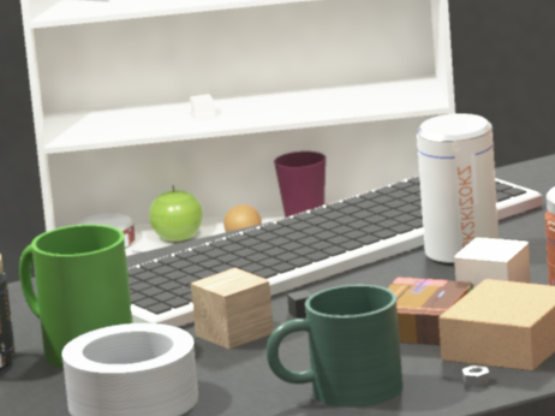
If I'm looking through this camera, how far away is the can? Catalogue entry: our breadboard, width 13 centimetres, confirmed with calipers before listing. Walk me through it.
Actual size: about 6.5 cm
Edges: (420, 191), (494, 187)
Size in the image = sqrt((494 - 420)^2 + (191 - 187)^2) = 74 px
Focal length: about 3550 px
Depth = focal length * actual size / size in the image = 3550 * 6.5 / 74 = 311.8 cm
